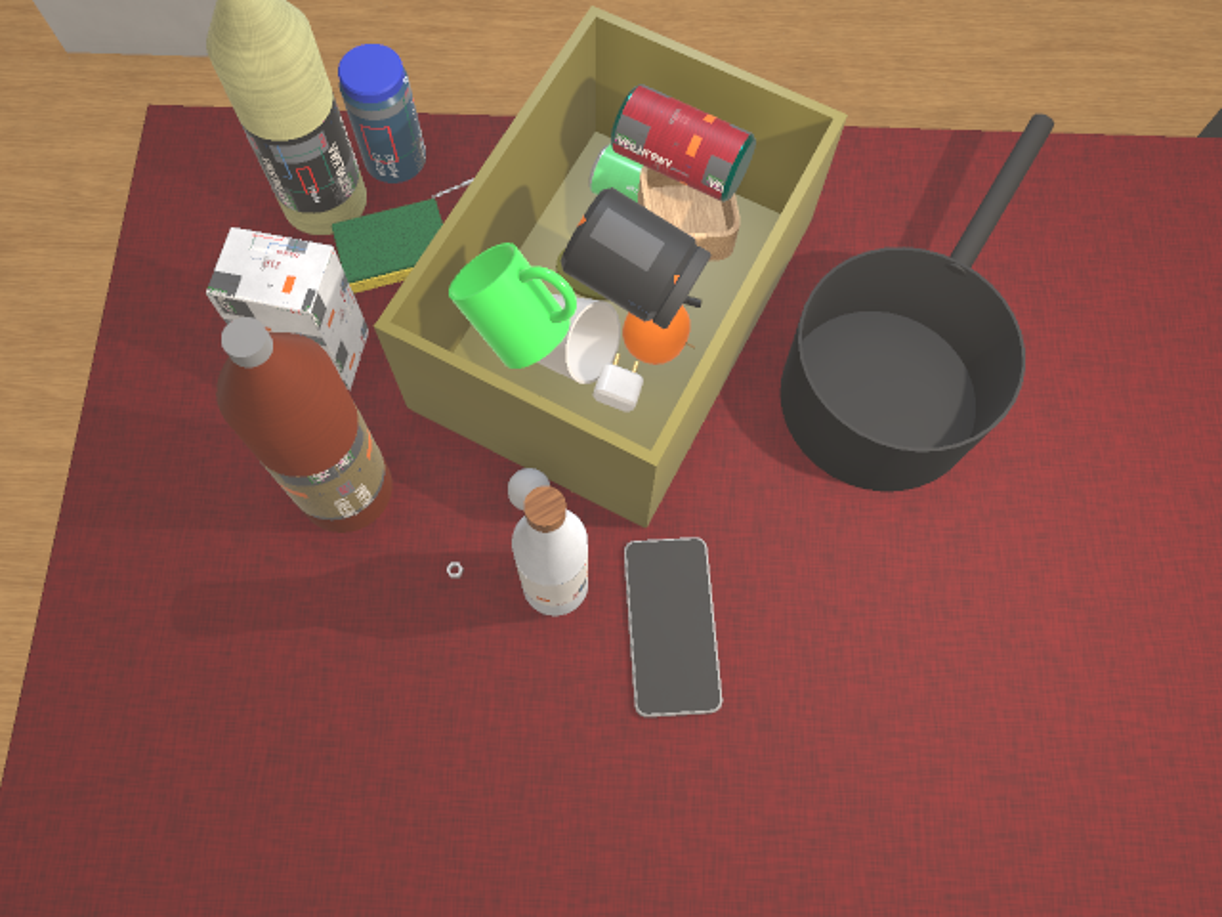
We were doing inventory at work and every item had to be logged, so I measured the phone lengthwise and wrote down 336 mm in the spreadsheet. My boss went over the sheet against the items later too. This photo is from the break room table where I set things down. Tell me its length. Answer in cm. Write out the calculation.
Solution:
Physical size ≈ 33.6 cm (given)
There's nothing to calculate: the length is 33.6 cm.
